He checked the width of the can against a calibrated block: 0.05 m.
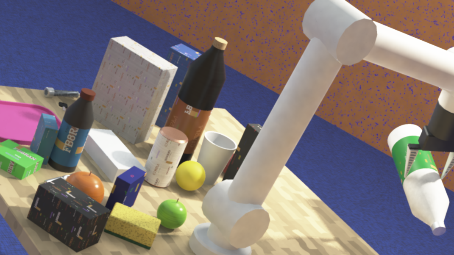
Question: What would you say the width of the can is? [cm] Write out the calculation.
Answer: Physical size ≈ 5.0 cm, as given
No estimate is needed, so the answer is 5.0 cm.
